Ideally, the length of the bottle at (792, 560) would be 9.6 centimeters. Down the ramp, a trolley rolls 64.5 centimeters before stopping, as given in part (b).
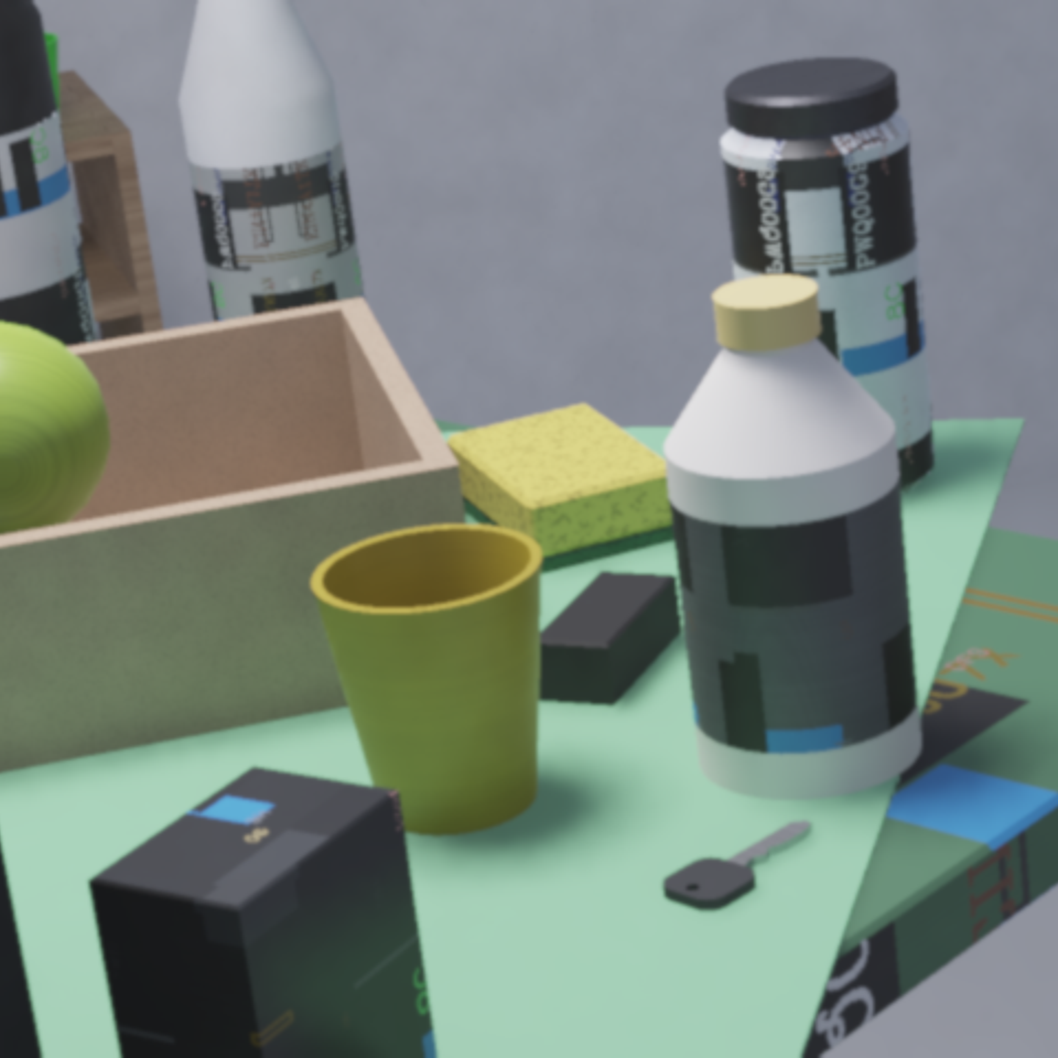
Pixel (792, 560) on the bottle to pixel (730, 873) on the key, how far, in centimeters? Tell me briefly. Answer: Somewhere around 9.1 centimeters.
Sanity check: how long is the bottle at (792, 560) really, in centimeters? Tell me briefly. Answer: Roughly 15.2 centimeters at its longest.
